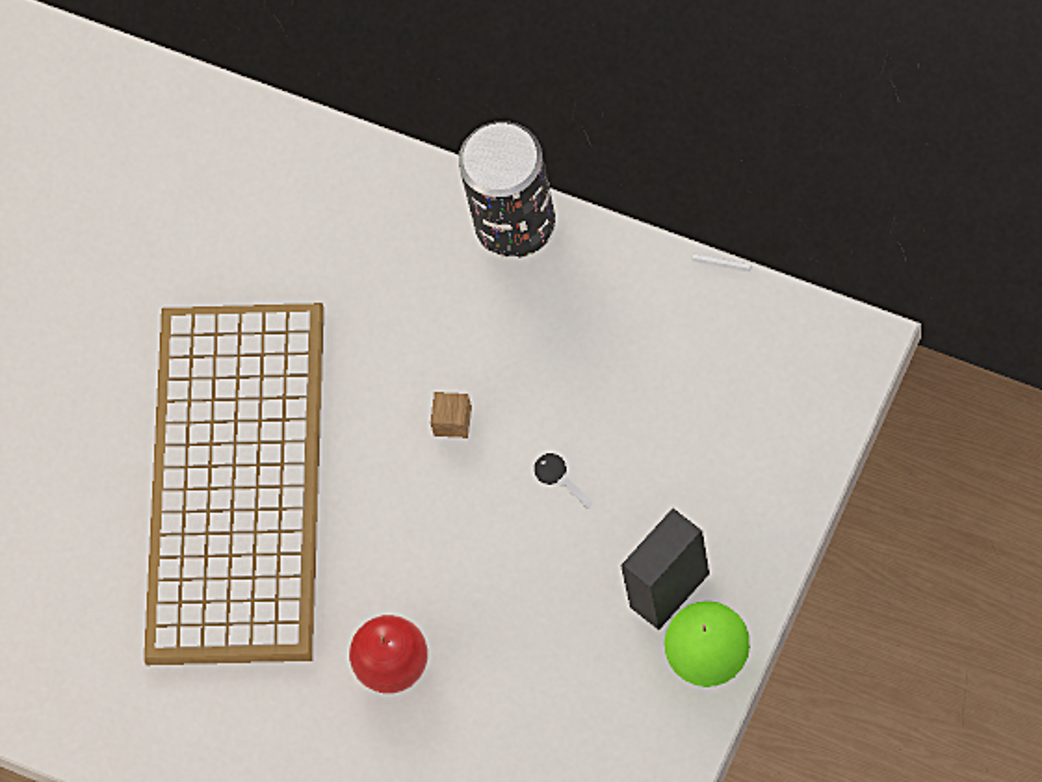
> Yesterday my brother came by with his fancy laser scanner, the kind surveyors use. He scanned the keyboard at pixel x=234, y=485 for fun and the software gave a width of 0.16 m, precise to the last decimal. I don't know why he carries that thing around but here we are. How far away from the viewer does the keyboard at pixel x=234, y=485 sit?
roughly 4.19 m
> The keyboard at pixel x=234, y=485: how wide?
0.16 m
